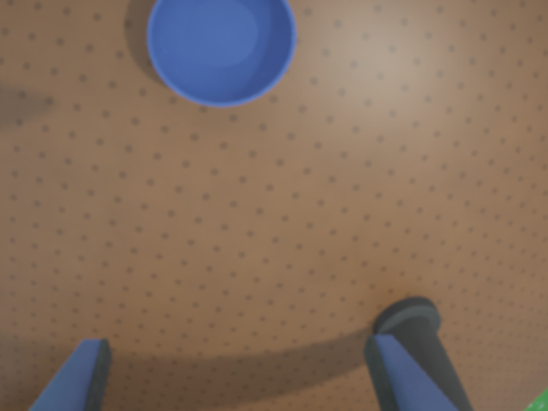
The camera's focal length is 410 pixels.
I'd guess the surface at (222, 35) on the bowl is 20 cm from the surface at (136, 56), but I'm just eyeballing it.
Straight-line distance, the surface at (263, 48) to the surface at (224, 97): 5.1 cm.
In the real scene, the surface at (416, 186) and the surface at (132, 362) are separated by 39.9 cm, point to point.
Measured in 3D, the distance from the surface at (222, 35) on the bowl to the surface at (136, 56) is 7.2 cm.
